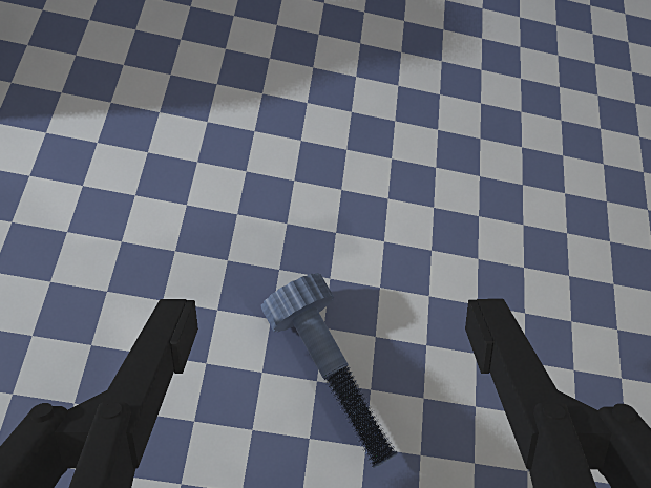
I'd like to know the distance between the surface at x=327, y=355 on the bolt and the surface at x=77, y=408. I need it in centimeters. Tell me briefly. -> I'd say 8.5 cm.
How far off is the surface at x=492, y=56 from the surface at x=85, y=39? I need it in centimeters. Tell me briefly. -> roughly 18.4 cm
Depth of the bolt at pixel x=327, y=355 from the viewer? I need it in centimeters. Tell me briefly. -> The bolt at pixel x=327, y=355 sits about 19.9 cm away.
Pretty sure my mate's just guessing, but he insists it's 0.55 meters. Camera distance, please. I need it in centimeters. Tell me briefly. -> Depth: 19.9 cm.
